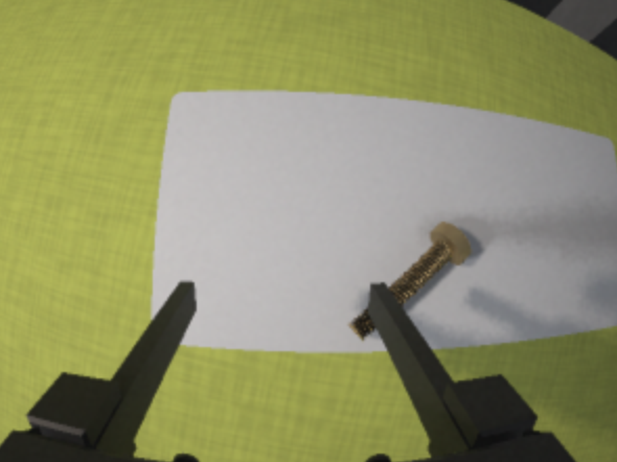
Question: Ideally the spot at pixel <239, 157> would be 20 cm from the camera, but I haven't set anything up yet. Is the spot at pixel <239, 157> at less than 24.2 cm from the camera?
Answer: no

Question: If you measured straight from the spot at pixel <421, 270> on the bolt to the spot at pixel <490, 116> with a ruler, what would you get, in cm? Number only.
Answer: 18.6

